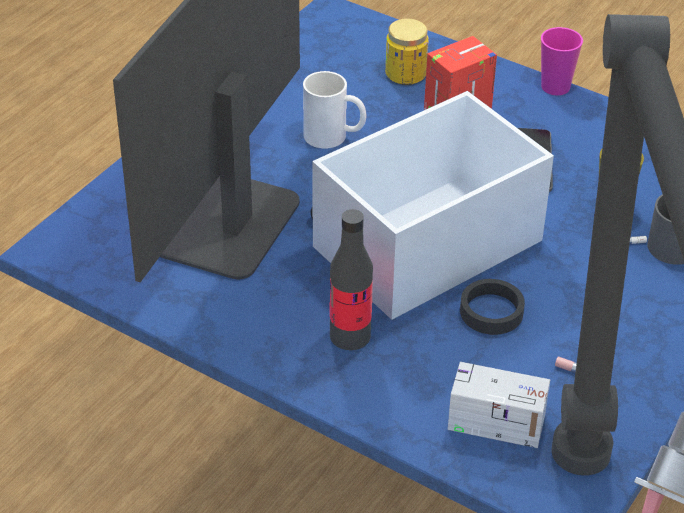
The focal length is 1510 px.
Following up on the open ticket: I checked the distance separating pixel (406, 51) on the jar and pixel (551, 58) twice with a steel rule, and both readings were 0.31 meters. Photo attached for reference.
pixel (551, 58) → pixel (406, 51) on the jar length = 0.31 meters.
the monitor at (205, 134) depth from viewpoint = 2.72 meters.
